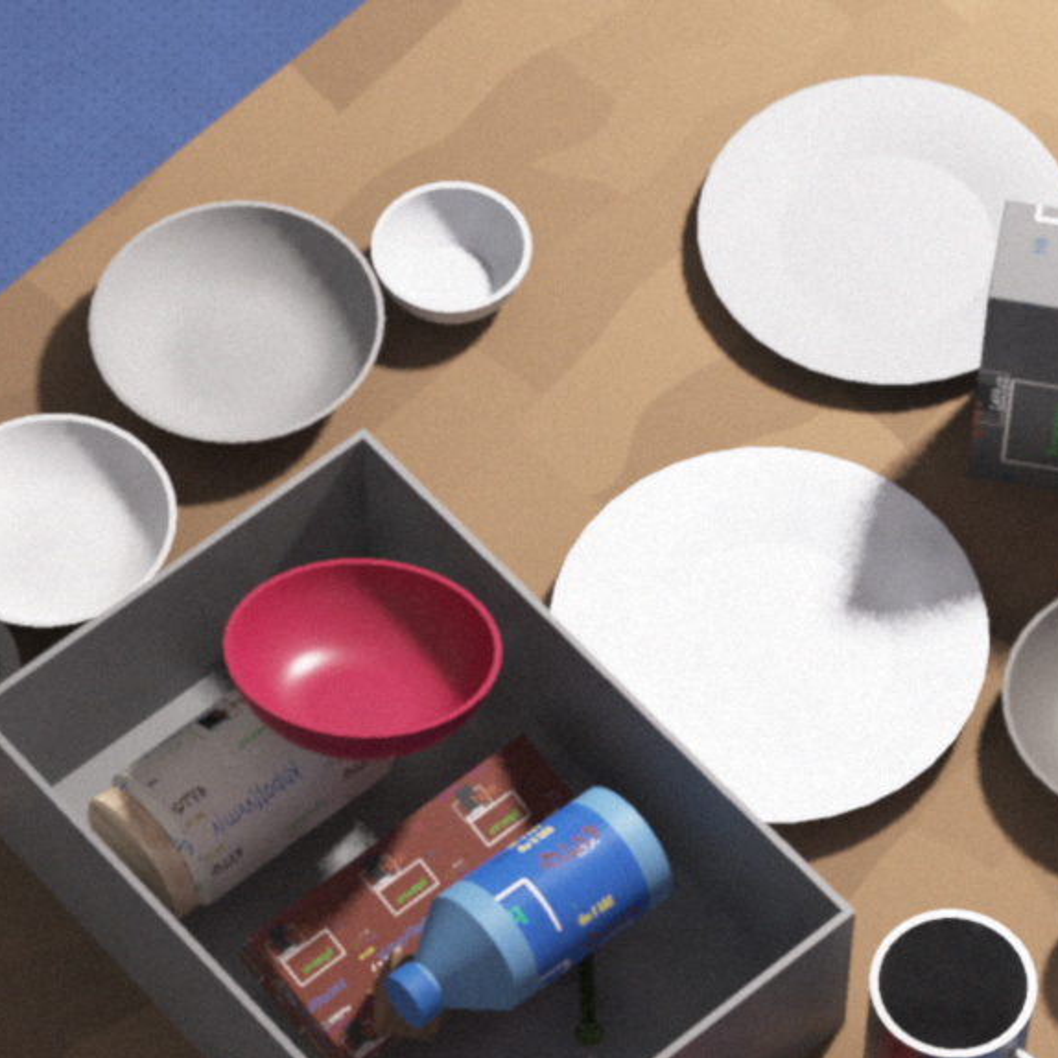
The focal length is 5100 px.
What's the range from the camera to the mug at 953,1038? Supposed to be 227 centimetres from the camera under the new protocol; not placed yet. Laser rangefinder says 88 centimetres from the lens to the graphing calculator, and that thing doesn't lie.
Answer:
about 261 centimetres
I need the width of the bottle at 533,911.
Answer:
about 7 centimetres
